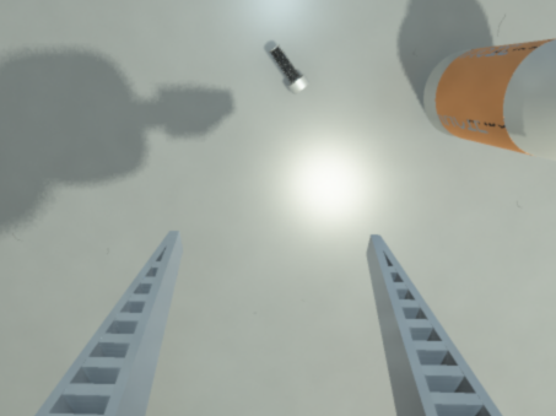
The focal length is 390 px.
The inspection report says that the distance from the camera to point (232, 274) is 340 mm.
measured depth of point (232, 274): 340 mm
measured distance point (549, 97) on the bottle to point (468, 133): 76 mm
